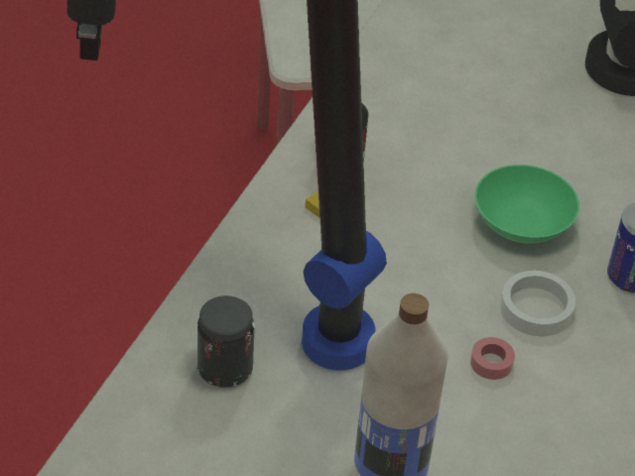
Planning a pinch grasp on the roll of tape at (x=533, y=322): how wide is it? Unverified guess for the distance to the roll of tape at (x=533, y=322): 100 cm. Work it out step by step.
Depth ~ 200.1 cm
Edges: (502, 296), (572, 310)
Span in pixels = sqrt((572 - 502)**2 + (310 - 296)**2) = 71 px
Focal length ~ 1530 px
True span = depth * span in pixels / focal length = 200.1 * 71 / 1530 = 9.3 cm
